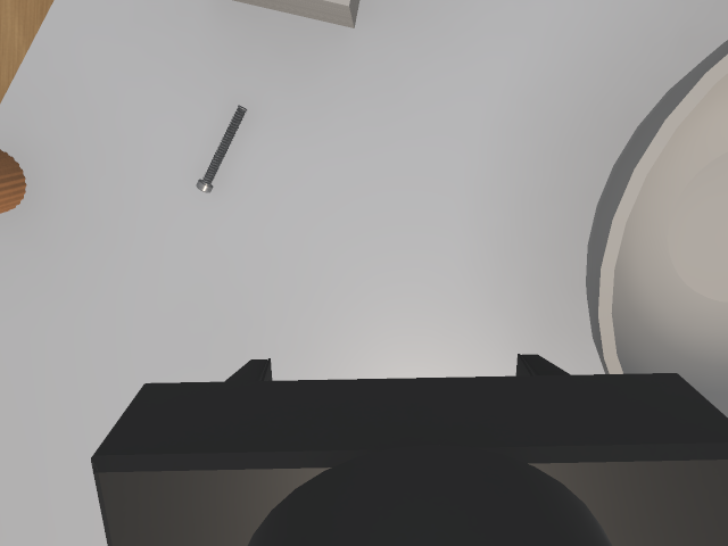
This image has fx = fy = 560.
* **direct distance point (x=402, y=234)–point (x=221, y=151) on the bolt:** 59 millimeters
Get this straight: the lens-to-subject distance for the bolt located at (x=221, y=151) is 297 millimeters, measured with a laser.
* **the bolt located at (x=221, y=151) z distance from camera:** 297 millimeters
